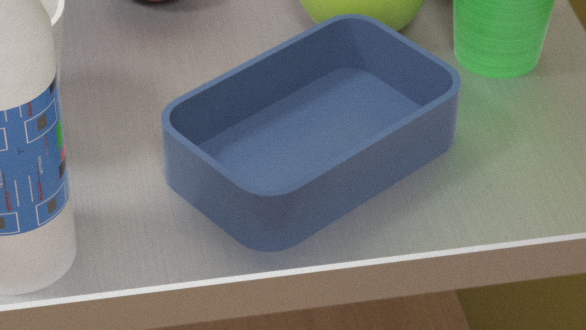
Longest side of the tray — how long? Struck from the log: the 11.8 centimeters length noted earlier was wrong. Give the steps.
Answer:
Depth ≈ 80.5 cm
Edge pixels: (184, 198), (445, 62)
Span in pixels = √((445 - 184)² + (198 - 62)²) = 294 px
Focal length ≈ 1500 px
Actual span = depth · span in pixels / focal length = 80.5 · 294 / 1500 = 15.8 cm
